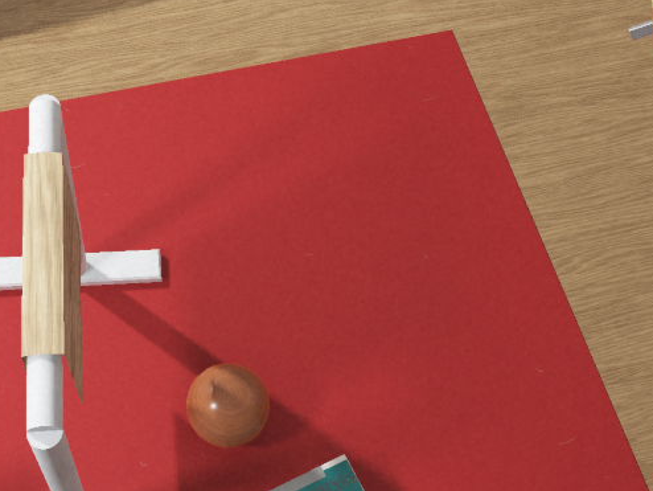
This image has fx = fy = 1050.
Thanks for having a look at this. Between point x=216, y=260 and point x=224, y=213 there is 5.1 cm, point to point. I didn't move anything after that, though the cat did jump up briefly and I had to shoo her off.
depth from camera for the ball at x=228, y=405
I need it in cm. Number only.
87.5

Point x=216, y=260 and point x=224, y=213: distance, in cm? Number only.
5.1

